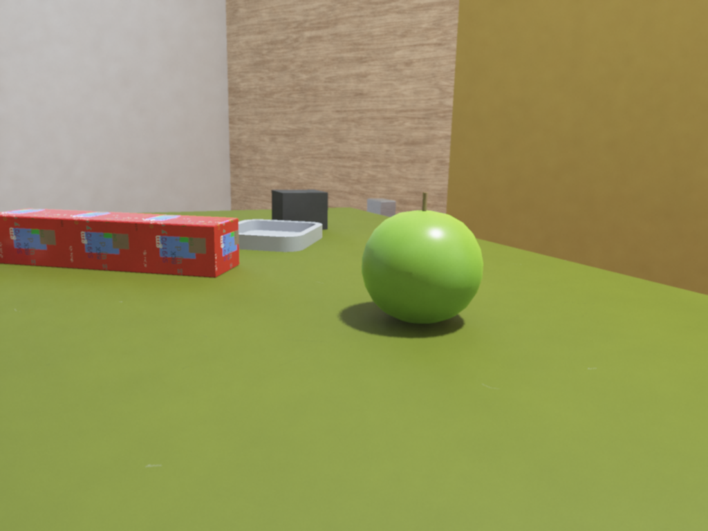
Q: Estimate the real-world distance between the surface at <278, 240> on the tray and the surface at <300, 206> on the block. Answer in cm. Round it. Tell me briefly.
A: Just about 13 centimetres.
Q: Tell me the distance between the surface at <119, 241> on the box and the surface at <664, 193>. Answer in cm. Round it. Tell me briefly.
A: Close to 56 centimetres.
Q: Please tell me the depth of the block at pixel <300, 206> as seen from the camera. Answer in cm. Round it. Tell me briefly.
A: Maybe 59 centimetres.
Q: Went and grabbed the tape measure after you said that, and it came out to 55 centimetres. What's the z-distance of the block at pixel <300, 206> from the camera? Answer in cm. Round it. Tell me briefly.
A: That's 55 centimetres.
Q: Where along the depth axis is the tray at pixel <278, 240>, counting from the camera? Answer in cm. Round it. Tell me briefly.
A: That's 44 centimetres.
